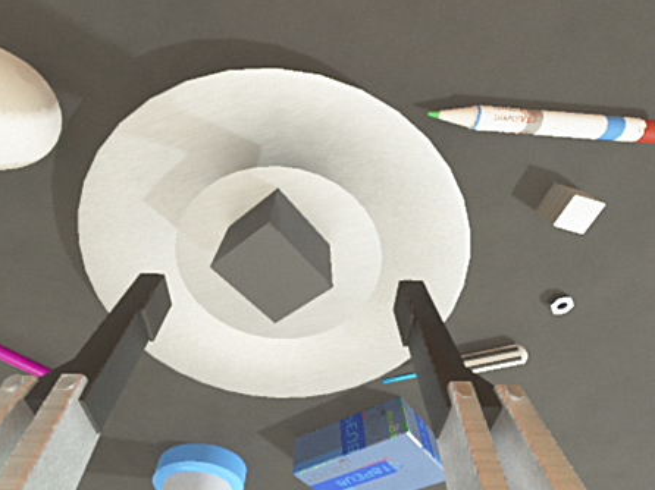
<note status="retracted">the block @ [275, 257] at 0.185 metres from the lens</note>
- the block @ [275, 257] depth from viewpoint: 0.171 metres
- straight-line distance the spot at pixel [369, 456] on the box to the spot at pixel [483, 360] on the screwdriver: 0.128 metres
